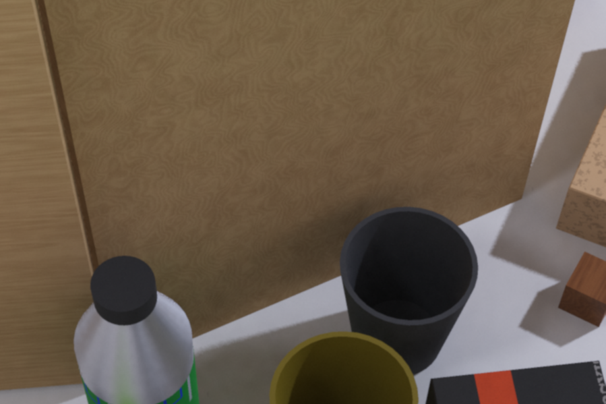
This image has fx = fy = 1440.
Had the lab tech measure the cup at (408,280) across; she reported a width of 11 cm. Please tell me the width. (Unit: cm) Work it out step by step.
Real size ~ 11.0 cm (from the question)
No estimate is needed, so the answer is 11.0 cm.
